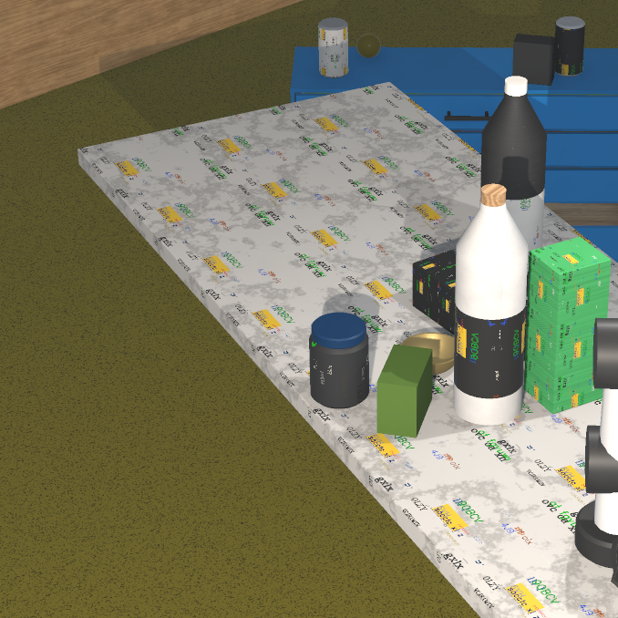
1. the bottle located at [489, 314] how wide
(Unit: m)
About 0.09 m.
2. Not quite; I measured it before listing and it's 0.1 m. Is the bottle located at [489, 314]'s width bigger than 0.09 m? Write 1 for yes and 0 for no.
1
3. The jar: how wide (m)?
About 0.09 m.
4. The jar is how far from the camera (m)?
About 3.01 m.
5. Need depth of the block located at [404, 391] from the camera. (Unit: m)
About 2.96 m.
